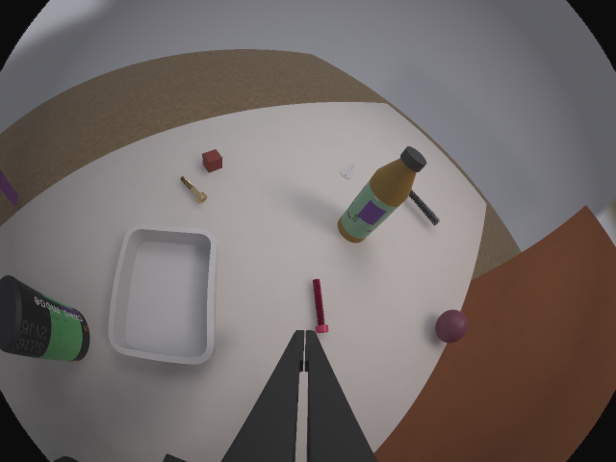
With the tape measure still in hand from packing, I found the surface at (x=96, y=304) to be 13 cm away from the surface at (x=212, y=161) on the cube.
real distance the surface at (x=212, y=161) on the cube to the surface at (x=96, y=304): 13 cm.
